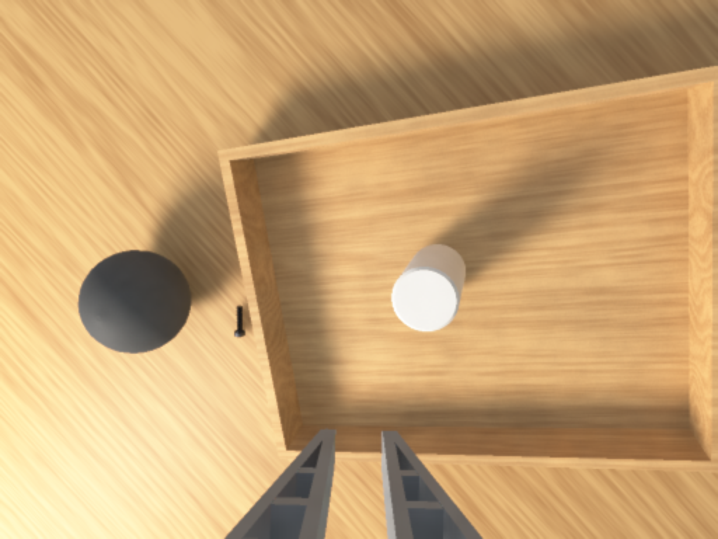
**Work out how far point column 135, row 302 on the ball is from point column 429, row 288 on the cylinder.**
6.8 inches

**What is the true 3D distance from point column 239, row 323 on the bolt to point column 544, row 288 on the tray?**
7.8 inches

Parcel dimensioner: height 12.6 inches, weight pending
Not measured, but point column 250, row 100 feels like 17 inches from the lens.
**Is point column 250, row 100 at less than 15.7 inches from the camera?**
yes

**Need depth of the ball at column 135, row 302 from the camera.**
11.4 inches

